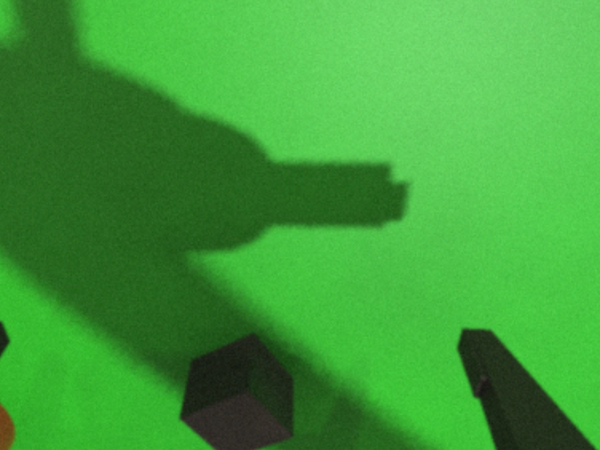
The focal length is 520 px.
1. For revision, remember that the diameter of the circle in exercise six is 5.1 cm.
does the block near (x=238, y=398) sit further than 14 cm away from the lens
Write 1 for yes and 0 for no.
1
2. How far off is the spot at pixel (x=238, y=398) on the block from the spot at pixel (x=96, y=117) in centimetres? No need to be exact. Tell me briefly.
Somewhere around 9 cm.
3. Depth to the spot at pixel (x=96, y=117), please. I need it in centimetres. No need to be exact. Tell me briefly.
Close to 15 cm.
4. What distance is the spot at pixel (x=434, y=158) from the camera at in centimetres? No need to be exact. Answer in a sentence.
It's 15 cm away.
